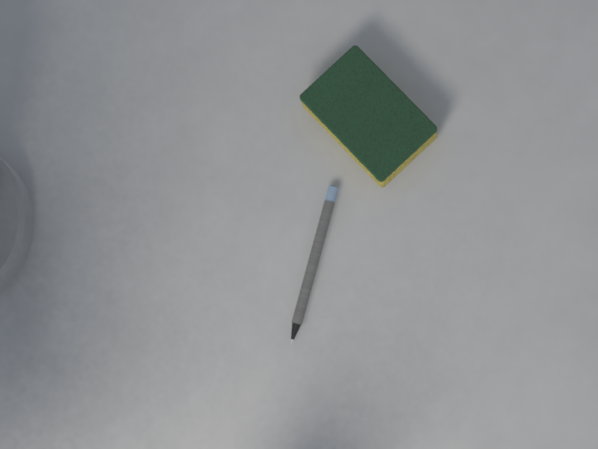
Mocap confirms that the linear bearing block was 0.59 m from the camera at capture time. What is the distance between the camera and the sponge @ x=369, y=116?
1.21 m or so.

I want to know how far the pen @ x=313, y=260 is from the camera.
Roughly 1.22 m from the viewpoint.

